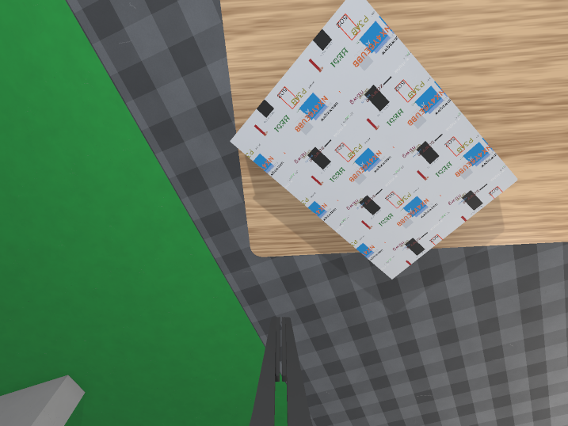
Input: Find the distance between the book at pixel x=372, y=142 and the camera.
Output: Around 21.9 cm.
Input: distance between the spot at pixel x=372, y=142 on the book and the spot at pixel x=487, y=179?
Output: Around 9.2 cm.
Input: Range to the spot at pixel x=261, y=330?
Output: Around 33.2 cm.
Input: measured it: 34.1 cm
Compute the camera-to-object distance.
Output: 34.1 cm.
